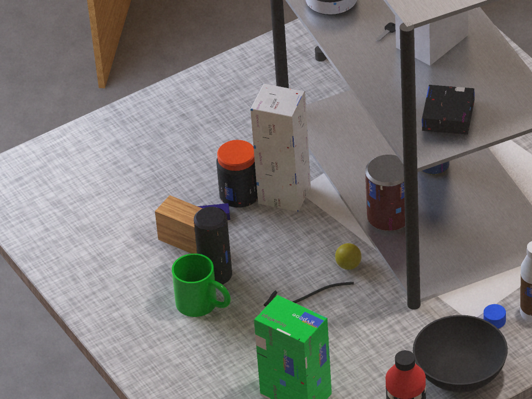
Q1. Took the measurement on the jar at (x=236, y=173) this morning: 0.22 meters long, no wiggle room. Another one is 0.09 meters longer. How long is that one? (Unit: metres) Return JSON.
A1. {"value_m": 0.31}

